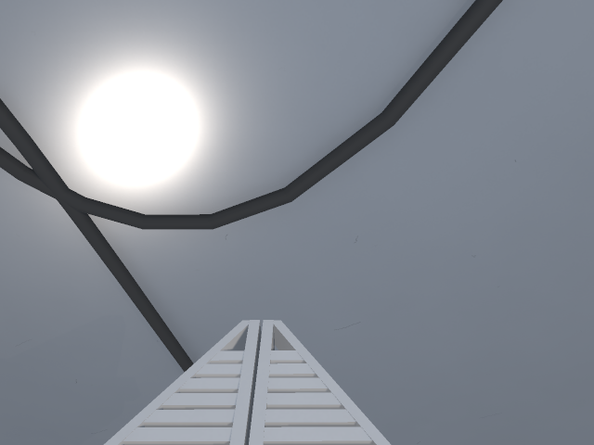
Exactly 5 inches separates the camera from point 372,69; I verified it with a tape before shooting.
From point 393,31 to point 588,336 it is 6 inches.
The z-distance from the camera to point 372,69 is 5 inches.
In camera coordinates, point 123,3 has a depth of 5 inches.
